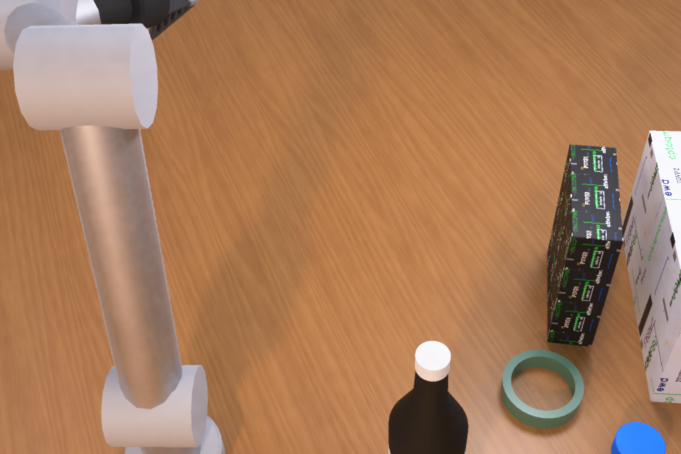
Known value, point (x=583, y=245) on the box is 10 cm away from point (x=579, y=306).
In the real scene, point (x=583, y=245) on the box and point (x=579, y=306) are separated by 10 cm, point to point.
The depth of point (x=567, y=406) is 92 cm.
